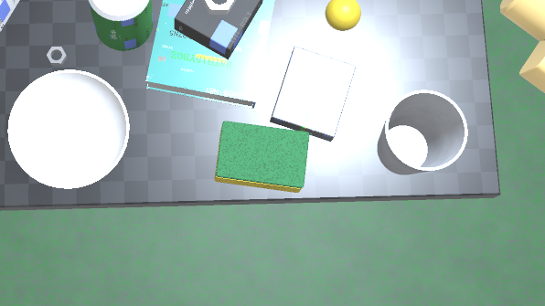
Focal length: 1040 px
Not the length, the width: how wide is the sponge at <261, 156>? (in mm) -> Approximately 66 mm.
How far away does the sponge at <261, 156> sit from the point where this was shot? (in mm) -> Approximately 1107 mm.
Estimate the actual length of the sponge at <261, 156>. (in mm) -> Approximately 94 mm.
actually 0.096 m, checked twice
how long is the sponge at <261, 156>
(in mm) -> 96 mm.
